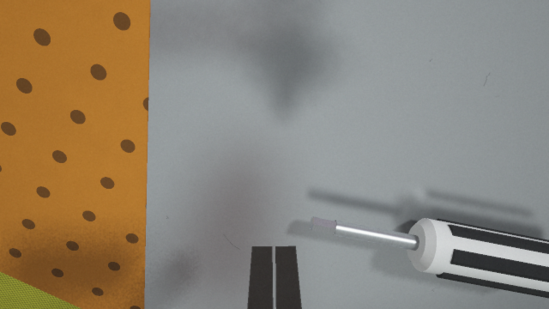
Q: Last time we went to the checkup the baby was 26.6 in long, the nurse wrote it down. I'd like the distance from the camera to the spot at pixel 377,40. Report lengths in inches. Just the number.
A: 4.9
